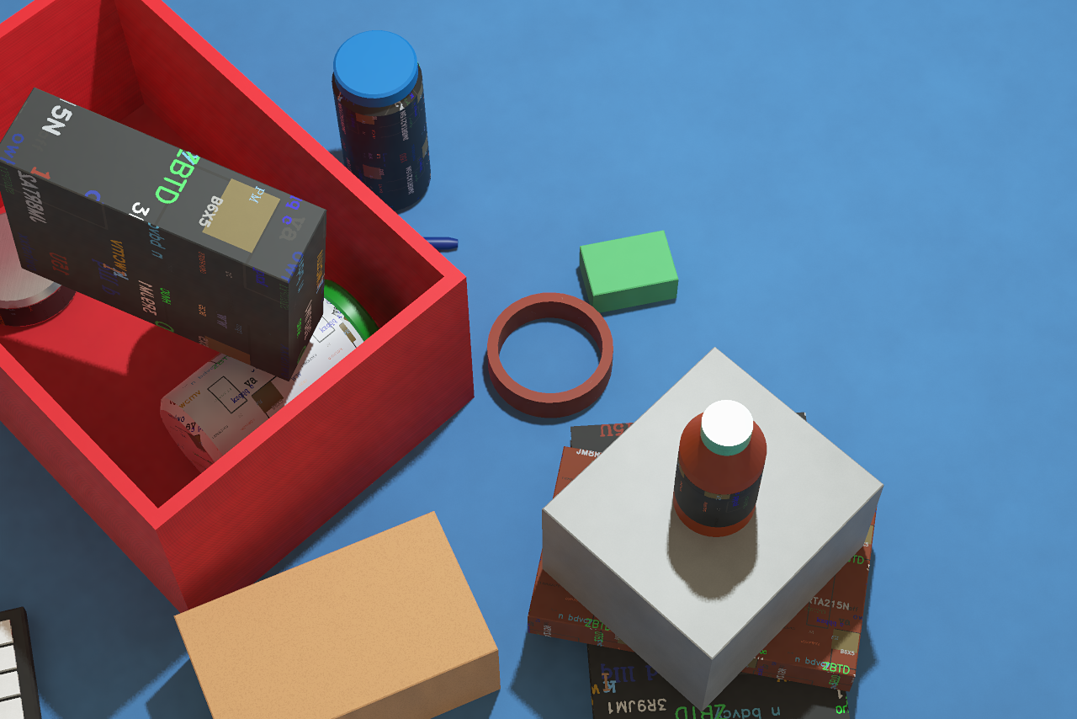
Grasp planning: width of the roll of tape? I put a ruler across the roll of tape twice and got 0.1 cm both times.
Roughly 0.1 meters. The 0.1 cm figure must have the wrong number or unit.
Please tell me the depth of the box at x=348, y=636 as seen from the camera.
1.3 meters
